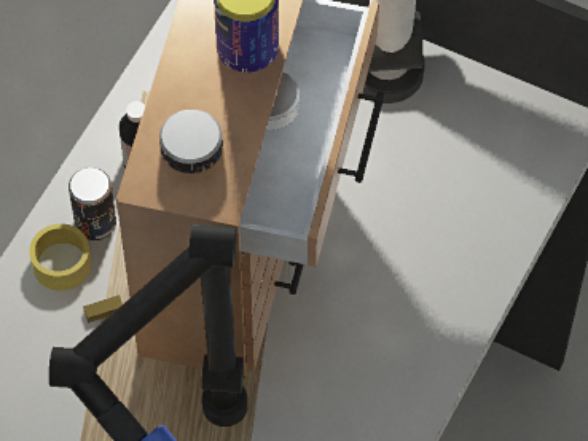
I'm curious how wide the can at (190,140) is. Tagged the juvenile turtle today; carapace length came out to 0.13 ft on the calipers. 0.3 ft
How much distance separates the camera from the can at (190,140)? 10 ft
